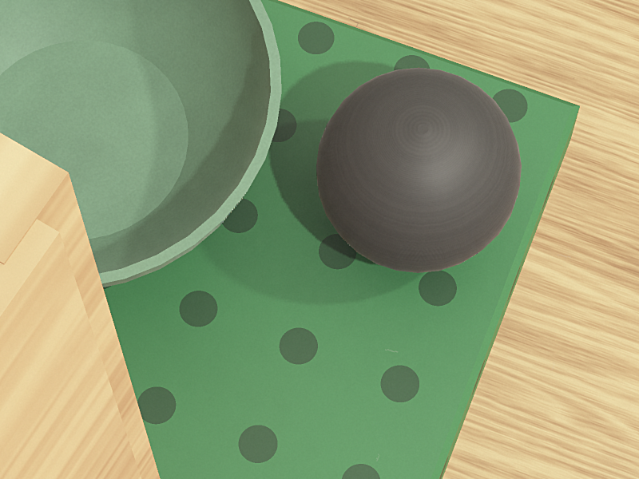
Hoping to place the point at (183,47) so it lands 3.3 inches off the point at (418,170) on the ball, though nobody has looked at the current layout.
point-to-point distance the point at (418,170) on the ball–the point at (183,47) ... 3.9 inches
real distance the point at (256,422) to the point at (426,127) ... 3.8 inches
